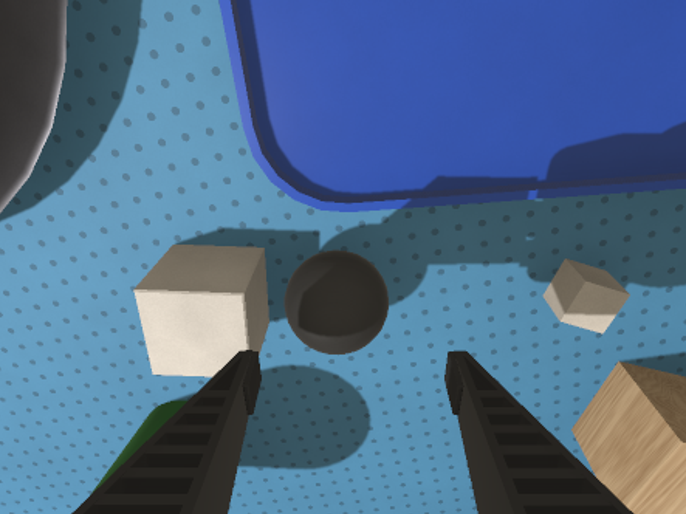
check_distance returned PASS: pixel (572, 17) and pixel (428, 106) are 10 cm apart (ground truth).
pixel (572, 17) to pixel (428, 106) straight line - 10 cm
